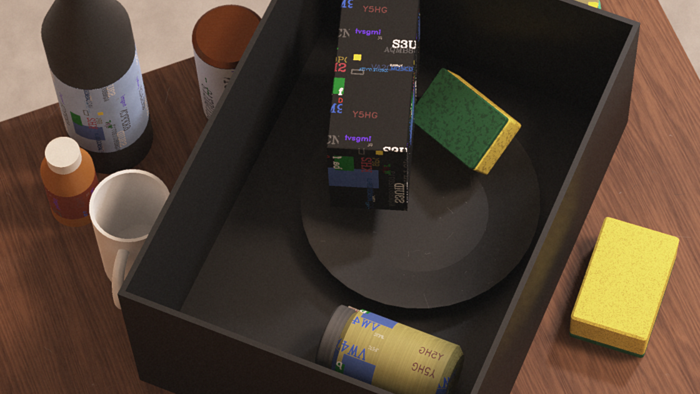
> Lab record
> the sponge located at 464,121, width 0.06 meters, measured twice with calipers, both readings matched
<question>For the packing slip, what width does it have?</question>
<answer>0.06 meters</answer>
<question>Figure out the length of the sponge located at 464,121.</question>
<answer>~0.09 meters</answer>
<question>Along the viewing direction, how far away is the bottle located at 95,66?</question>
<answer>~2.2 meters</answer>
